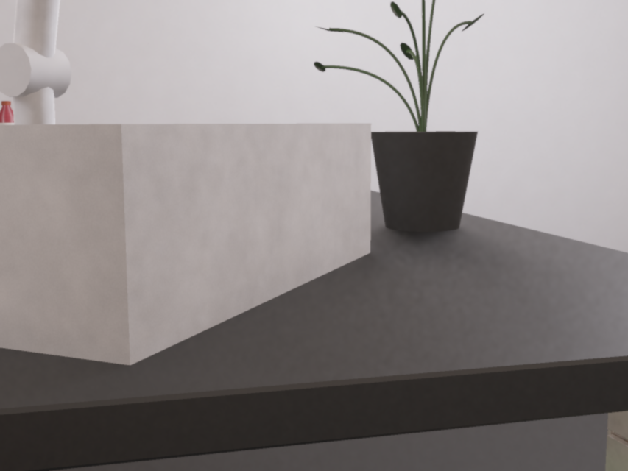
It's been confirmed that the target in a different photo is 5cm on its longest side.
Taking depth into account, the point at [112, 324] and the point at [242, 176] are 14cm apart.
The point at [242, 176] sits 50cm from the camera.
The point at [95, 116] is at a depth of 360cm.
